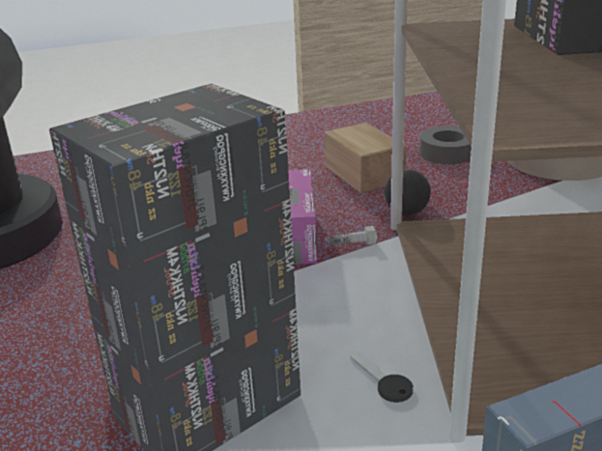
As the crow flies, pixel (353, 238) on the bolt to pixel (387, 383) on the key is 17 cm.
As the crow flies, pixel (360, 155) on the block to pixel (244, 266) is 31 cm.
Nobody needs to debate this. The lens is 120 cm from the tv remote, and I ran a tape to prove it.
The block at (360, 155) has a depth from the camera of 64 cm.
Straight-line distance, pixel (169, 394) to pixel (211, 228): 9 cm.
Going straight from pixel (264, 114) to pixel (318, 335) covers 19 cm.
